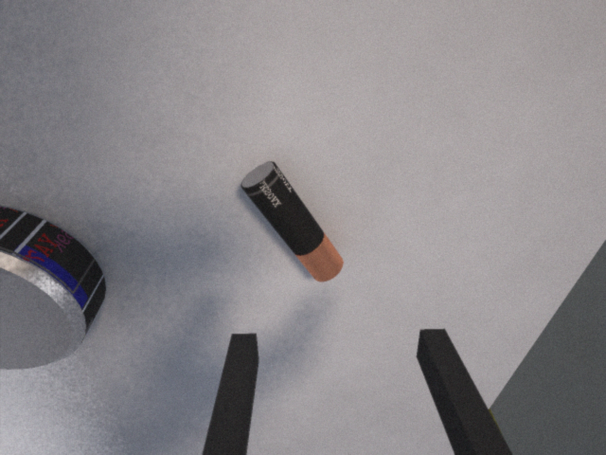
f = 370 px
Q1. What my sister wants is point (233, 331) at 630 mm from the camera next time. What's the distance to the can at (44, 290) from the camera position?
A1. 158 mm

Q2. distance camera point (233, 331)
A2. 233 mm

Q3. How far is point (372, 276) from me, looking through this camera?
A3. 211 mm

